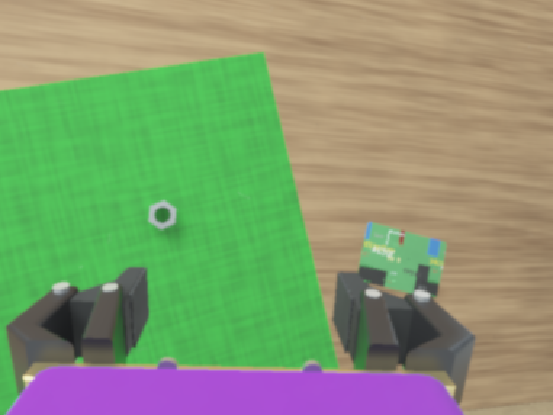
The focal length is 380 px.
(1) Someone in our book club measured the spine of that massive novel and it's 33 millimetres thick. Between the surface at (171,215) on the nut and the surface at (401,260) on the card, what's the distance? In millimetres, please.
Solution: 212
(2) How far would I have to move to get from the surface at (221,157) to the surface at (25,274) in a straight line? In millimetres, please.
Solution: 169
